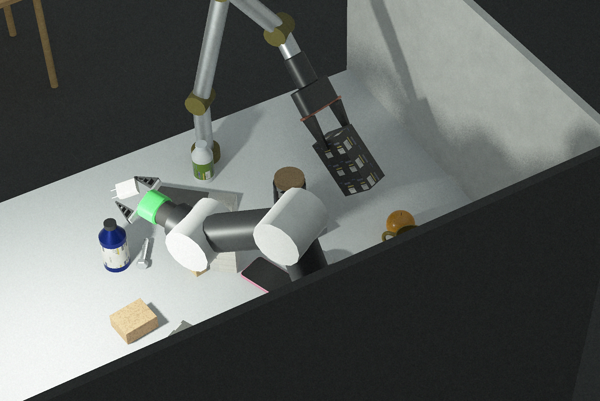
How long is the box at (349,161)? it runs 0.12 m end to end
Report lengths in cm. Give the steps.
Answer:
Physical size ≈ 12.0 cm (from the question)
Answer: 12.0 cm
